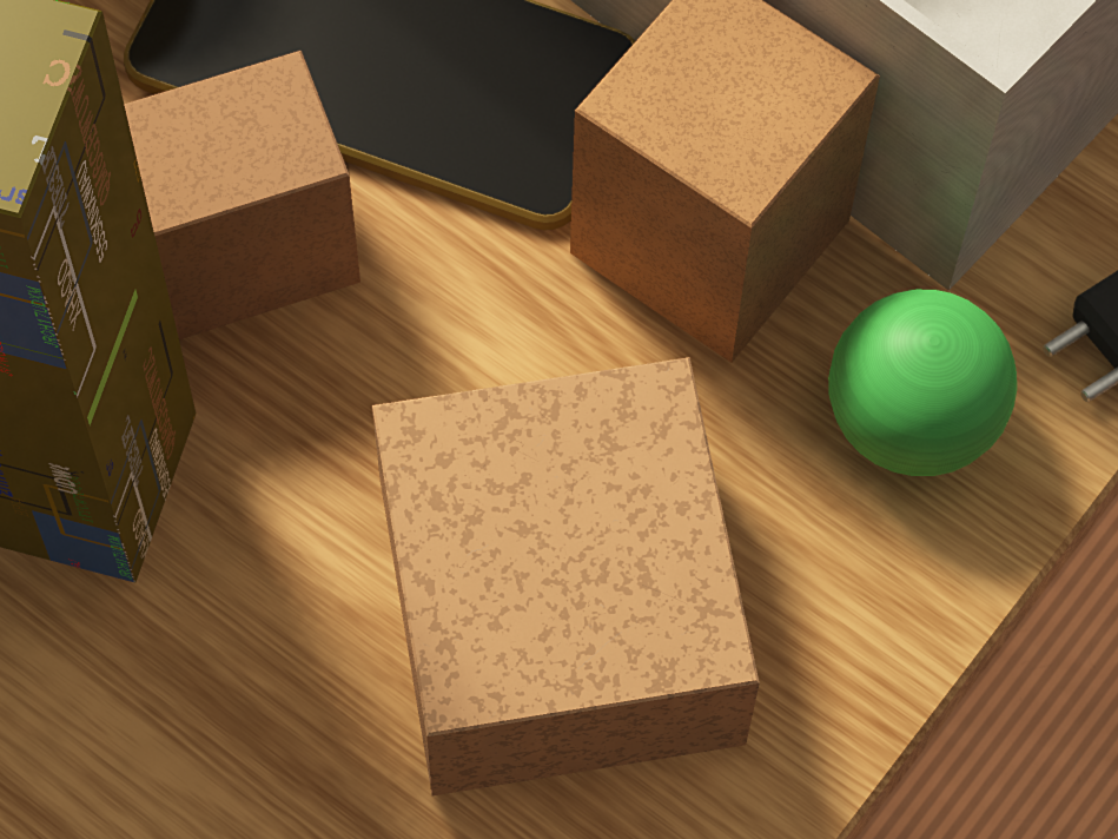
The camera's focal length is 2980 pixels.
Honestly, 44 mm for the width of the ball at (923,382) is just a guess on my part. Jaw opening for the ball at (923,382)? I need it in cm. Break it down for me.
Depth ≈ 88.9 cm
Edges: (828, 382), (1016, 382)
Apparent size = 1016 − 828 = 188 px
True size = depth × apparent size / focal length = 88.9 × 188 / 2980 = 5.6 cm
